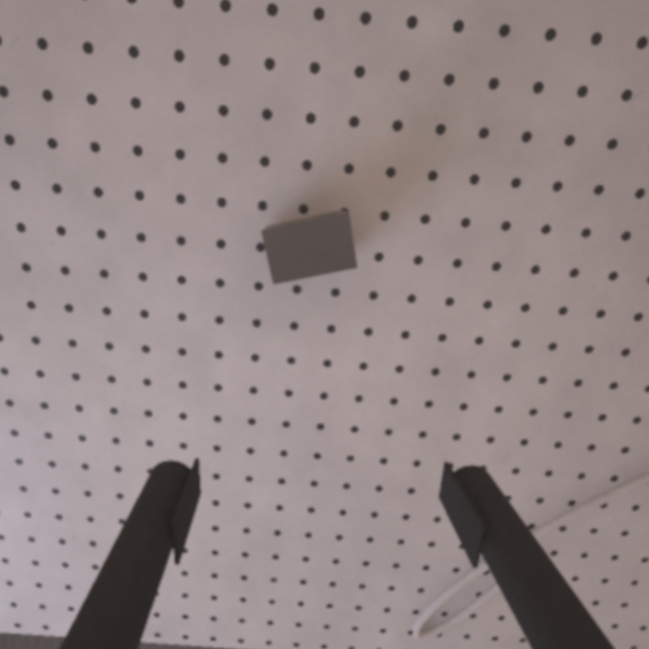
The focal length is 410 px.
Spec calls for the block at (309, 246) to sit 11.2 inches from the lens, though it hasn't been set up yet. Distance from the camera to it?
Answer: about 8.3 inches
